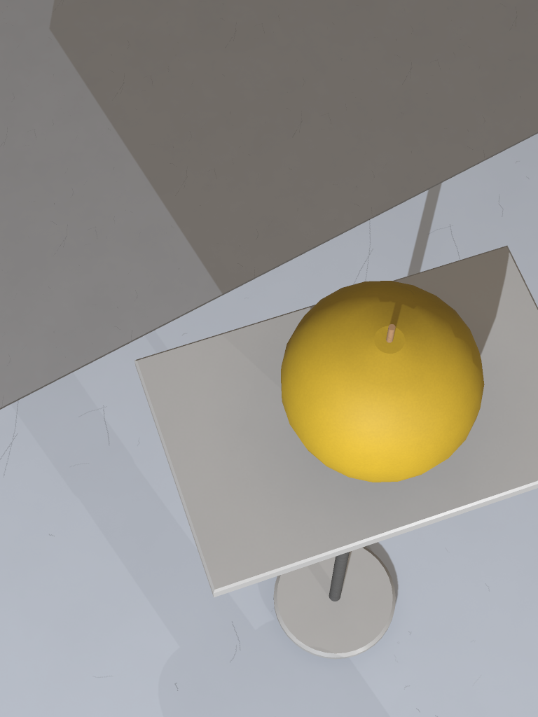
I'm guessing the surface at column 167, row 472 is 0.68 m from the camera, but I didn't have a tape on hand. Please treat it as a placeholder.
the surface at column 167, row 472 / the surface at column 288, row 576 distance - 0.106 m
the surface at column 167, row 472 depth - 0.861 m
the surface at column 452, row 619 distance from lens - 0.82 m
